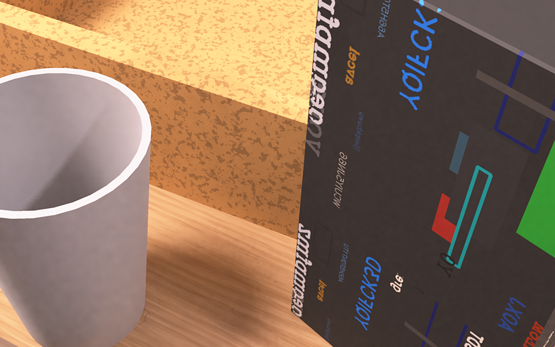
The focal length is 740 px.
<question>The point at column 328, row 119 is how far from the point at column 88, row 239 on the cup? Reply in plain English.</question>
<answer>They're about 90 mm apart.</answer>
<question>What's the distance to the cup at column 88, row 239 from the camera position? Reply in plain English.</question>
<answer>Close to 249 mm.</answer>
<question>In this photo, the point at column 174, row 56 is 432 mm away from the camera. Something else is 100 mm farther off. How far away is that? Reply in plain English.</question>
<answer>That comes to 532 mm.</answer>
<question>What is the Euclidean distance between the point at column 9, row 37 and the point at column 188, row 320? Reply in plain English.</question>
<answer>It comes to 151 mm.</answer>
